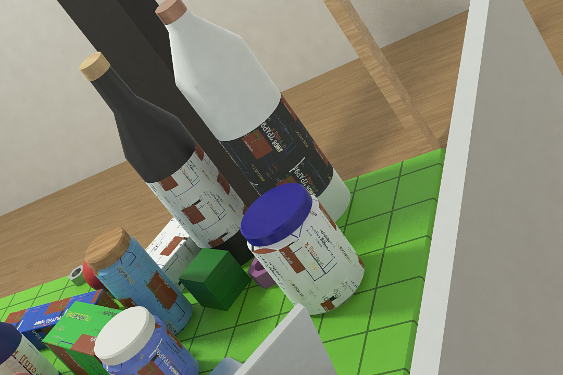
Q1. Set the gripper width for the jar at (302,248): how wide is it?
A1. Approx. 8.3 centimeters.

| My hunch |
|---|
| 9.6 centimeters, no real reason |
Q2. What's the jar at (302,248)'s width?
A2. Approx. 8.3 centimeters.

